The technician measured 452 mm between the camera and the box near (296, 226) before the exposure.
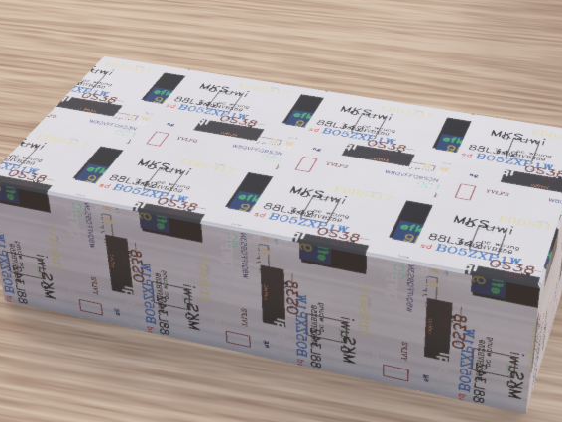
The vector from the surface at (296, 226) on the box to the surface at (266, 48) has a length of 244 mm.
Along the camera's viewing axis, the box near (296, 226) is 452 mm out.
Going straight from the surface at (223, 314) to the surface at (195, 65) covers 219 mm.
